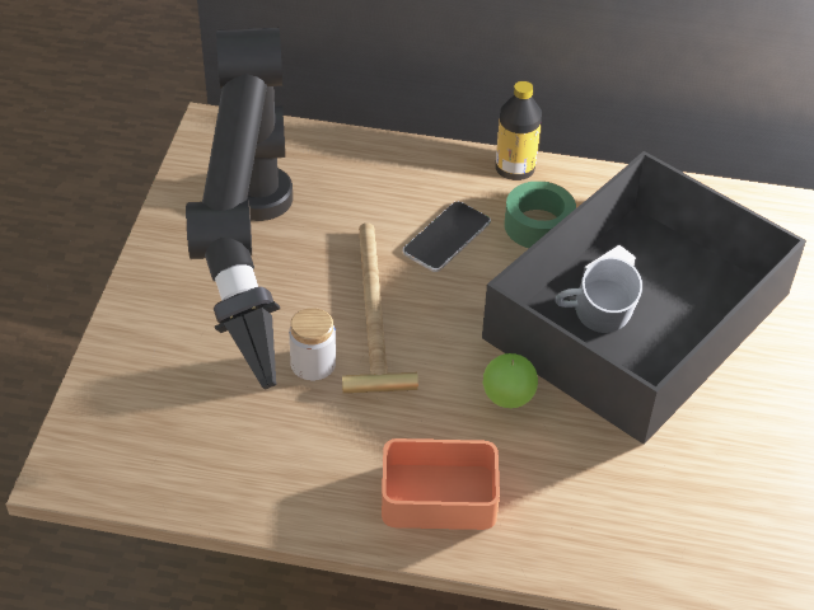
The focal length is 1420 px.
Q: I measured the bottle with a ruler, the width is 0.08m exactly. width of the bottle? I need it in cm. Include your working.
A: Physical size = 8.0 cm (given)
There's nothing to calculate: the width is 8.0 cm.
